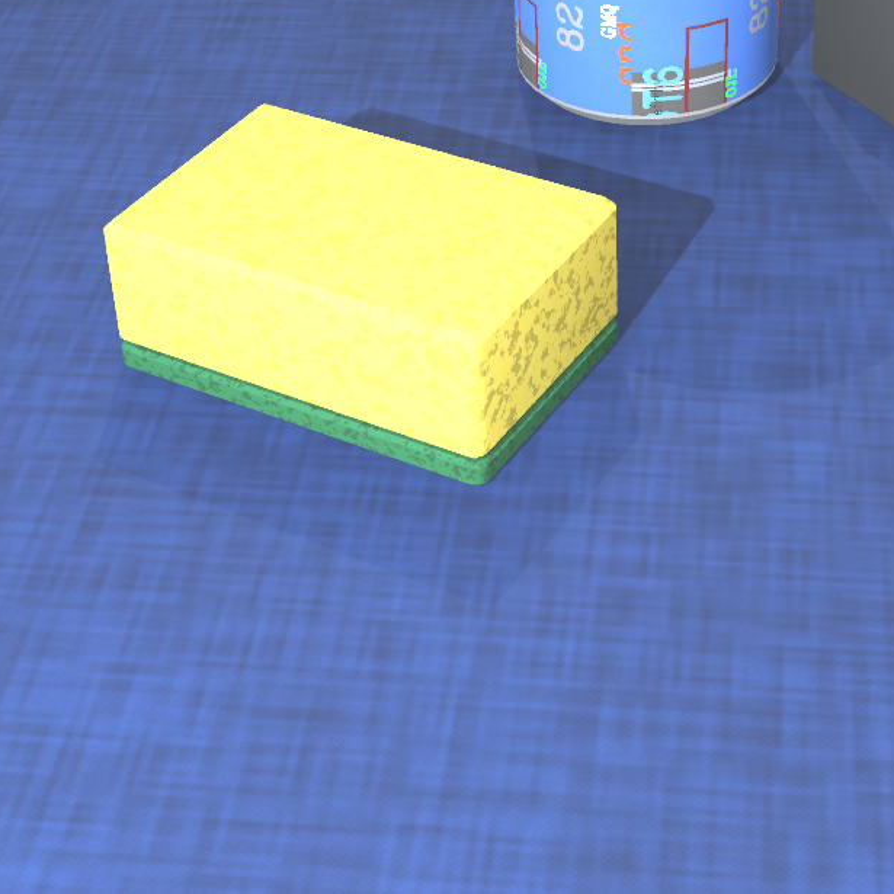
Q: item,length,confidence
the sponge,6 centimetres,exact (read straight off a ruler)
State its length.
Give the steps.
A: True size ≈ 6.0 cm (given)
So the length is 6.0 cm.
